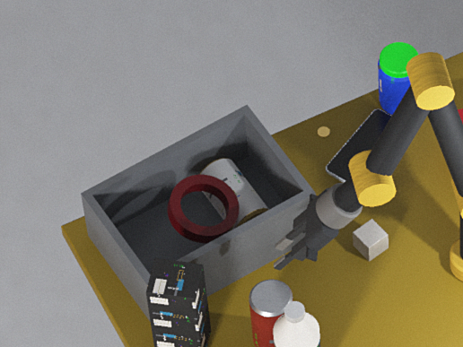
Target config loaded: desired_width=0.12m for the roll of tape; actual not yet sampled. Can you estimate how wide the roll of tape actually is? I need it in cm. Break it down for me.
Depth ≈ 500.3 cm
Endpoints: (171, 193), (234, 224)
Span in the image = √((234 − 171)² + (224 − 193)²) = 70 px
Focal length ≈ 3260 px
True span = depth × span in the image ÷ focal length = 500.3 × 70 ÷ 3260 = 10.7 cm
